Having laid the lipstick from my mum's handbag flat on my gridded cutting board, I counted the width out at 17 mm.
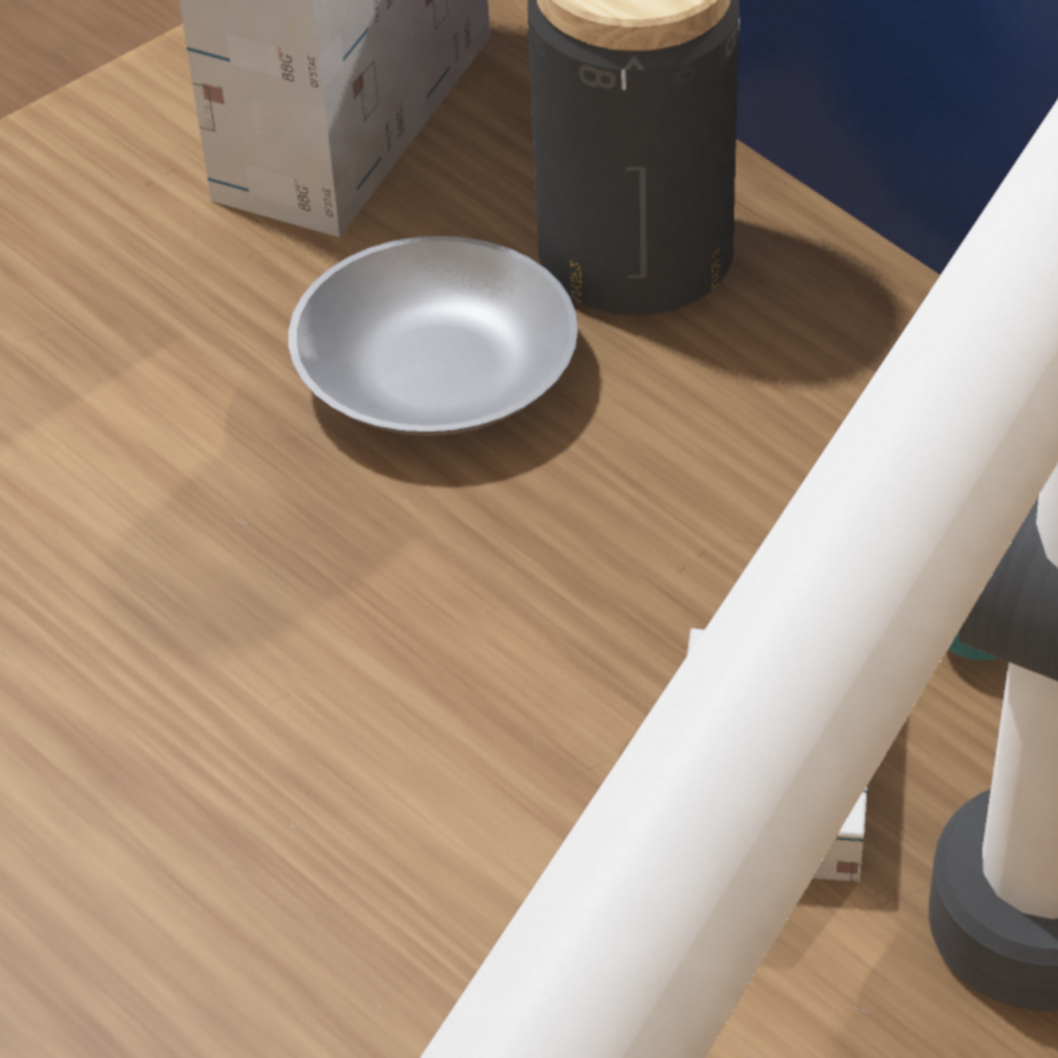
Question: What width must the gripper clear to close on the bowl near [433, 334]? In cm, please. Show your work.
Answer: Distance from the camera ≈ 110.8 cm
Edges: (289, 336), (575, 336)
Size in the image = 575 - 289 = 286 px
Focal length ≈ 2740 px
True size = distance from the camera * size in the image / focal length = 110.8 * 286 / 2740 = 11.6 cm
